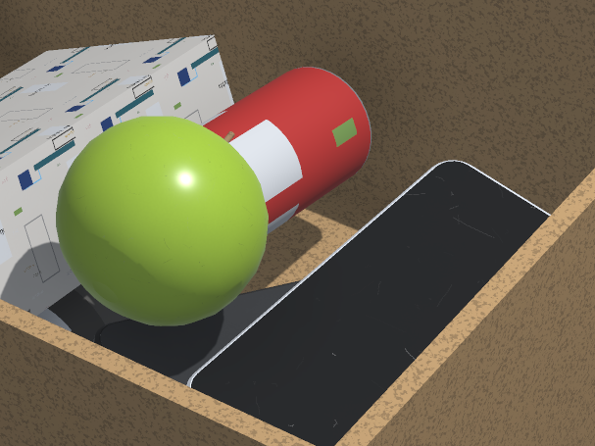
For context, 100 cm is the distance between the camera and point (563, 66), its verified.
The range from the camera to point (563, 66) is 100 cm.
